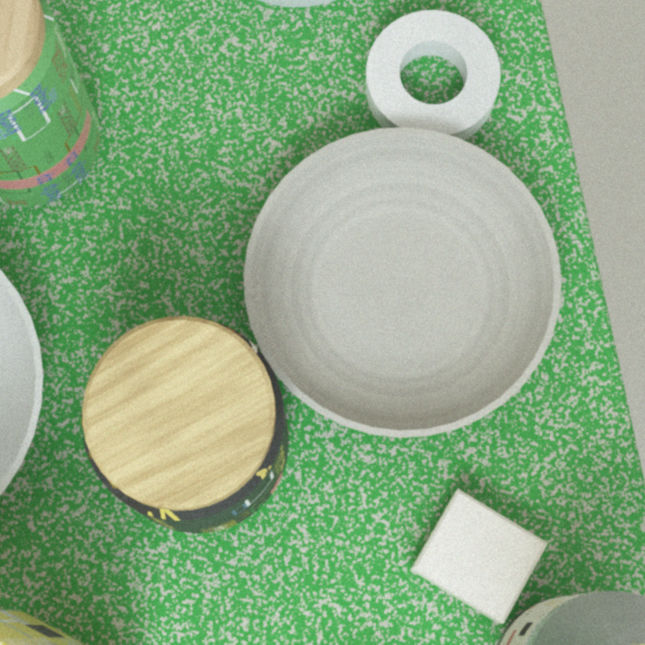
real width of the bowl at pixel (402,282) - 14.1 centimeters
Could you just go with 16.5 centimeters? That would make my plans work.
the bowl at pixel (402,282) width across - 14.1 centimeters
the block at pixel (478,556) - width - 4.5 centimeters
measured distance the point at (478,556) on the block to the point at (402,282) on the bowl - 12.9 centimeters
